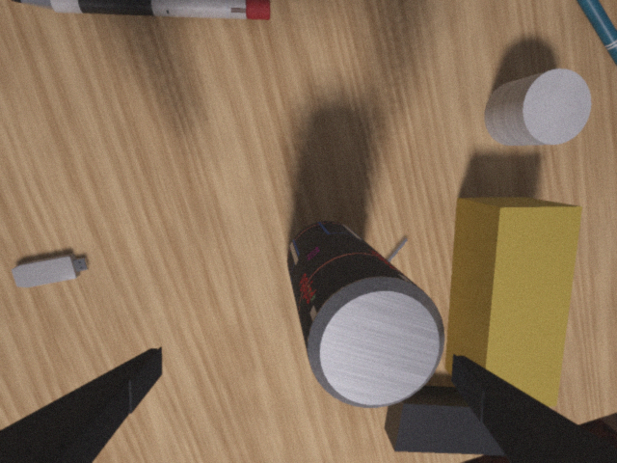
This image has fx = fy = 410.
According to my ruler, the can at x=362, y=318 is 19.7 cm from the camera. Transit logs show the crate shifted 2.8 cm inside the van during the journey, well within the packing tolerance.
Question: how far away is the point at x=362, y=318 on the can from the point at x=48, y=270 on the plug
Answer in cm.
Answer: 28.3

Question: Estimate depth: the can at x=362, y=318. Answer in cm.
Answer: 19.7

